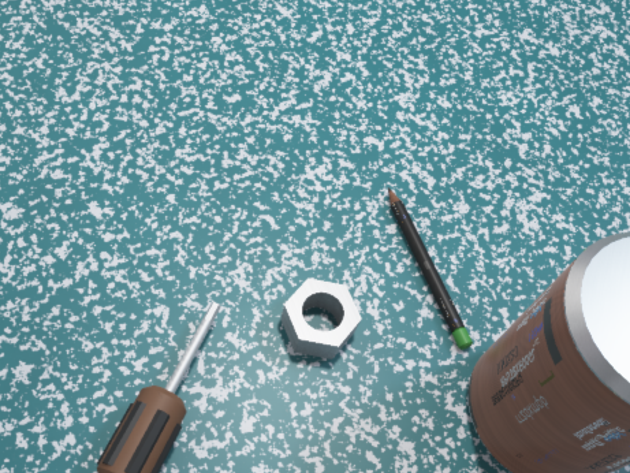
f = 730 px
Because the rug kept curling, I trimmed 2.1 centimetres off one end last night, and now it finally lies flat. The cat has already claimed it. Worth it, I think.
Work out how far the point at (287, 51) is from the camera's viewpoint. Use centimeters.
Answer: roughly 45.1 centimetres
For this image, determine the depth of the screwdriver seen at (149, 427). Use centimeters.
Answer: roughly 30 centimetres
